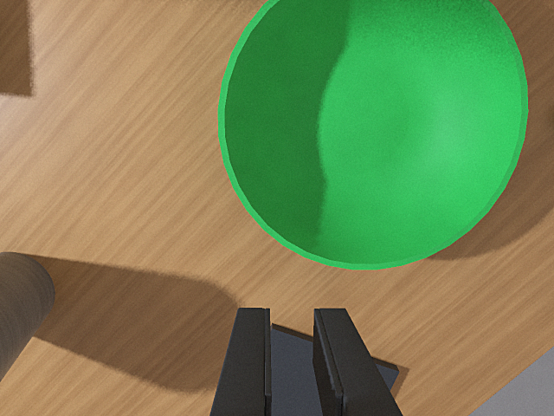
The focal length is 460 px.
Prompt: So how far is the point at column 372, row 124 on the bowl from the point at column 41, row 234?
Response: approx. 19.3 cm

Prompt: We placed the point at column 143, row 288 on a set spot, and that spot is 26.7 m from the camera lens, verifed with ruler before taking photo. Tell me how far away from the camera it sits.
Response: About 26.7 cm, going by the photo. Is 26.7 m a typo?

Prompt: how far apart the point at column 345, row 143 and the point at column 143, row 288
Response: approx. 14.2 cm

